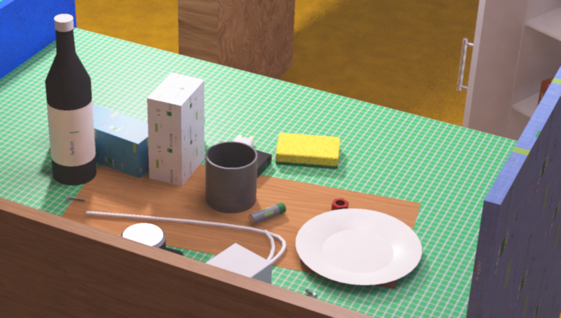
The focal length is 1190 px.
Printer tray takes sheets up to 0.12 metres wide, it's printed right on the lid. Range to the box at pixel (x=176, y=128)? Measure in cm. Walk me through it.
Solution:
Physical span ≈ 19.1 cm
Opposite edges: (175, 73), (175, 184)
Apparent span = 184 - 73 = 111 px
Distance = focal length · physical span / apparent span = 1190 · 19.1 / 111 = 204.8 cm
